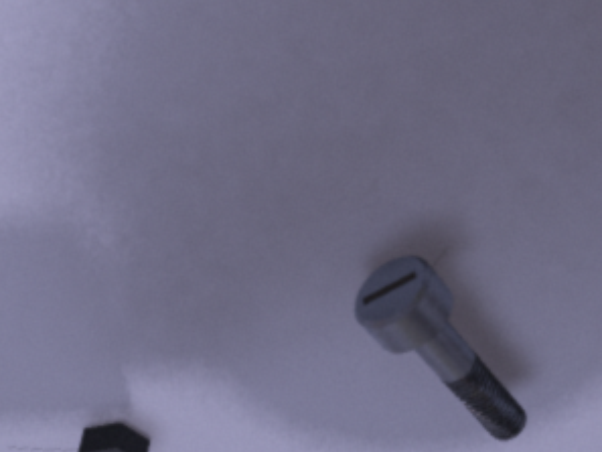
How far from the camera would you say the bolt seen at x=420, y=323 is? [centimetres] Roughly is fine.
Its depth is about 12 cm.
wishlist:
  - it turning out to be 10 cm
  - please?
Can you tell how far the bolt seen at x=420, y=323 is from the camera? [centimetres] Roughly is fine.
12 cm, roughly.
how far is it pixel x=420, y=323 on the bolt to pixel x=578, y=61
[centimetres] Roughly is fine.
Around 4 cm, point to point.
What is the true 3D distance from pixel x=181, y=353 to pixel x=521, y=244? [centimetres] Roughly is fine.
approx 5 cm
